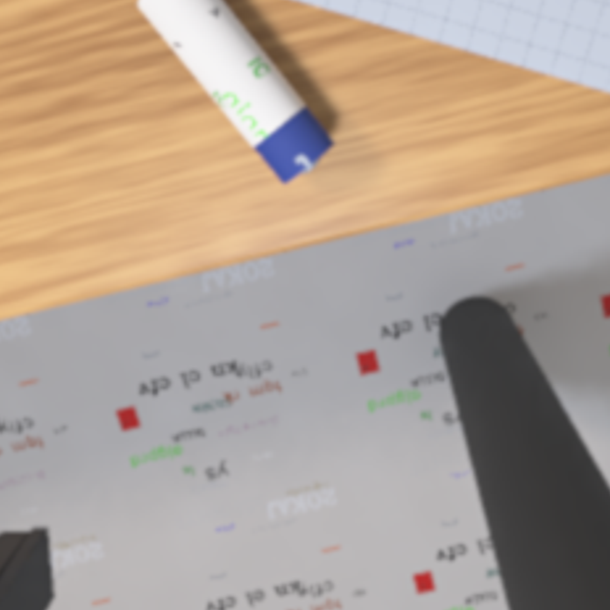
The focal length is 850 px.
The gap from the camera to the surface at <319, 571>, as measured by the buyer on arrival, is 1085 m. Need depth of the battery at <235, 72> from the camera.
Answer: about 248 mm
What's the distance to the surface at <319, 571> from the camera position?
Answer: It looks closer to 1085 mm, so I'd double-check that 1085 m.
